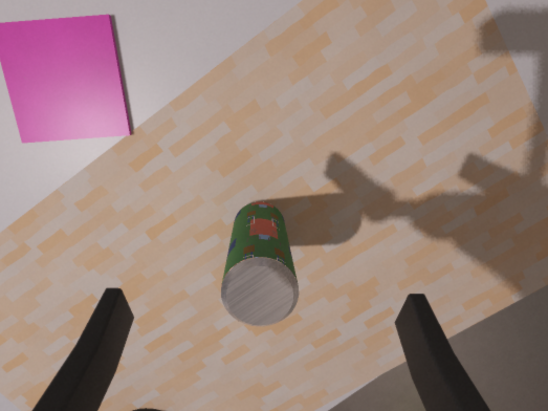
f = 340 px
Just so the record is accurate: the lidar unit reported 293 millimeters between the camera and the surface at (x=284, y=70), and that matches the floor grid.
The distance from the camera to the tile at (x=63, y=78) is 281 millimeters.
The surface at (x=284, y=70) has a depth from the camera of 293 millimeters.
